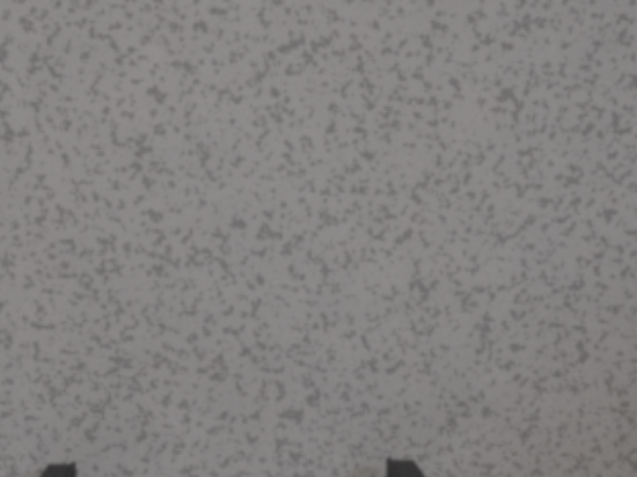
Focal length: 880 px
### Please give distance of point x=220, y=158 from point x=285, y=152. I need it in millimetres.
12

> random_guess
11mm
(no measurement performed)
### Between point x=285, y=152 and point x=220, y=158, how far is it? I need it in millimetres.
12

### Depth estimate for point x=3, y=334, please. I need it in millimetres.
167

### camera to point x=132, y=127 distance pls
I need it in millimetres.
162

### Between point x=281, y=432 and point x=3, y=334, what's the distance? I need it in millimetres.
59

